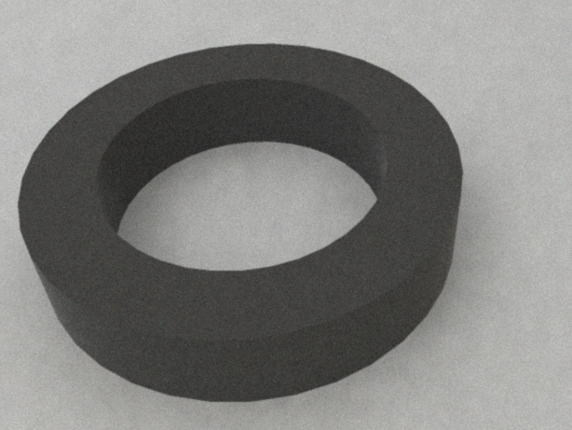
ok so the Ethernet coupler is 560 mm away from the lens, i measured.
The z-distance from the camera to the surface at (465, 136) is 241 mm.
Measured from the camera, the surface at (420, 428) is 170 mm away.
